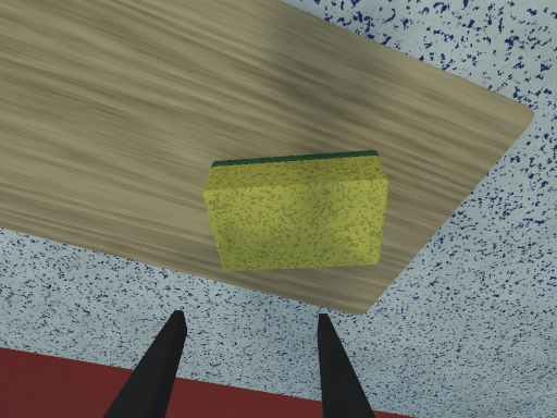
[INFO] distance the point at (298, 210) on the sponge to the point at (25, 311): 0.32 m
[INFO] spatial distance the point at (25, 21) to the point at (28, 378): 2.08 m
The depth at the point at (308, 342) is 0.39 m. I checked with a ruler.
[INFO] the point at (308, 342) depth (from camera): 0.39 m
